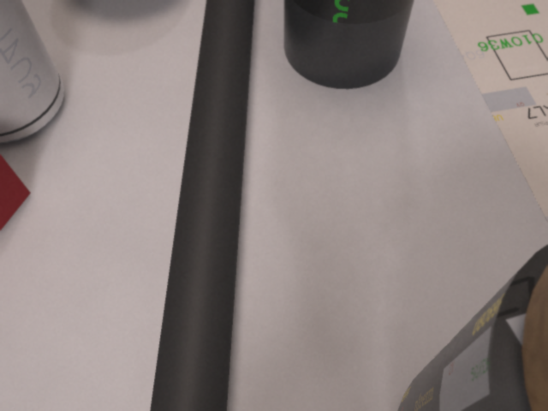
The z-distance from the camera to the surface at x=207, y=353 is 17.2 cm.
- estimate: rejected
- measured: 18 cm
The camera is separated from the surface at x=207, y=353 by 18 cm.
